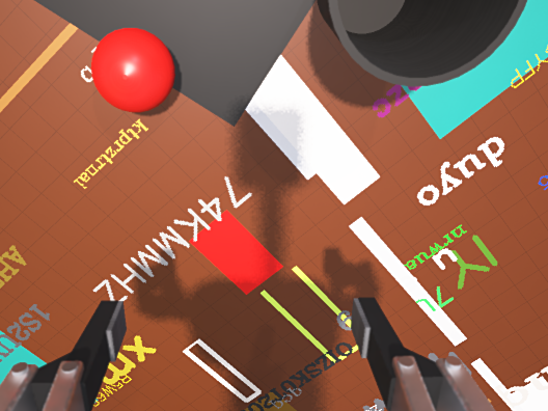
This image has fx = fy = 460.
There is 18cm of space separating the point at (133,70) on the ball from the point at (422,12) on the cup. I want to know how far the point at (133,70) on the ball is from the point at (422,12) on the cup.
18cm
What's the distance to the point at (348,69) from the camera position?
33.5cm
